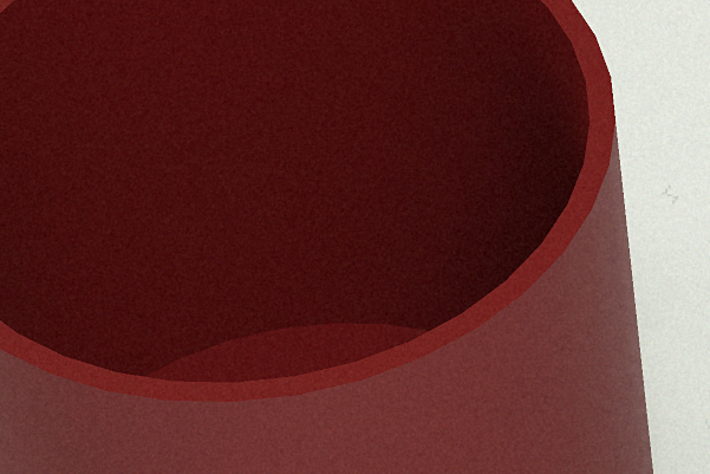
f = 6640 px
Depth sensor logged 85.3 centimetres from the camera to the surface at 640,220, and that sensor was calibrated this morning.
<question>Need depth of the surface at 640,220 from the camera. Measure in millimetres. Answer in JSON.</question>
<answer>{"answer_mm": 853}</answer>
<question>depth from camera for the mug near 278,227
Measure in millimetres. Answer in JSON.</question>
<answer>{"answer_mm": 828}</answer>
